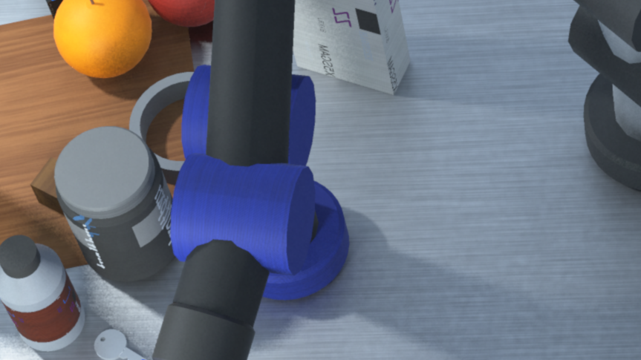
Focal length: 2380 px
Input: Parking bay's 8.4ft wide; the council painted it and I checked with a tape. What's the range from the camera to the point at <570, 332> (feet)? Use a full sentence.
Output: Seen from the camera, the point at <570, 332> lies at a depth of 5.9ft.
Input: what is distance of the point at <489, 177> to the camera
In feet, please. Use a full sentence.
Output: The z-distance from the camera to the point at <489, 177> is 6.1ft.
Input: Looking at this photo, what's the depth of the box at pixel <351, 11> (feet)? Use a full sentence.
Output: The camera is separated from the box at pixel <351, 11> by 6ft.
